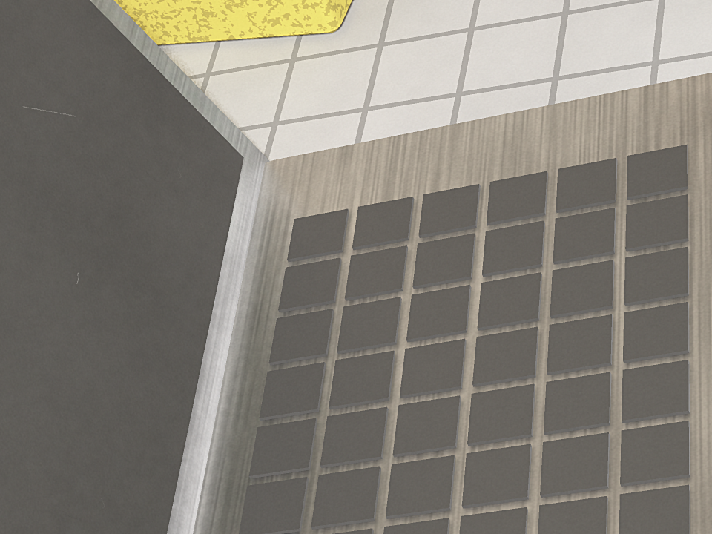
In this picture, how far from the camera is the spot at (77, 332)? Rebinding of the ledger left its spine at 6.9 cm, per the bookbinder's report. 52.2 cm
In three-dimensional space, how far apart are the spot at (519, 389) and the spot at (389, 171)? 10 cm
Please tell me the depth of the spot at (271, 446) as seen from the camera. 54.1 cm
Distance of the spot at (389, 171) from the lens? 60.3 cm
